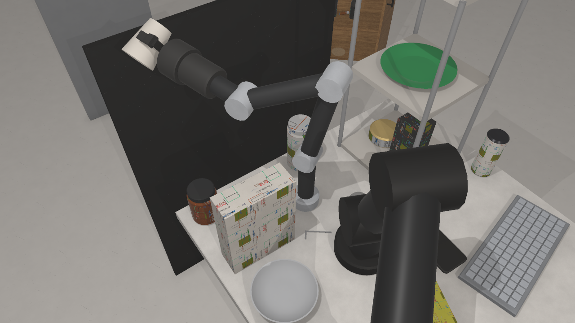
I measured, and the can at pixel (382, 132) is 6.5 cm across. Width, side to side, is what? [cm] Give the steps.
Actual size ≈ 6.5 cm (your figure)
No estimate is needed, so the answer is 6.5 cm.
